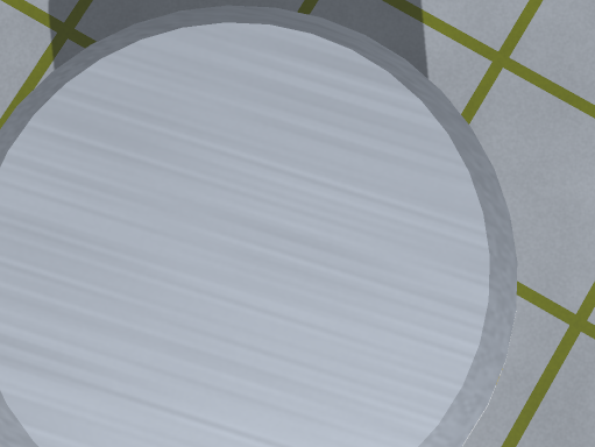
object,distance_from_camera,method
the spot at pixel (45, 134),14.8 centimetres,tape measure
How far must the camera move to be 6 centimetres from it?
8.8 centimetres
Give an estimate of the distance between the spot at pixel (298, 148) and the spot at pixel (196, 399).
2.7 centimetres
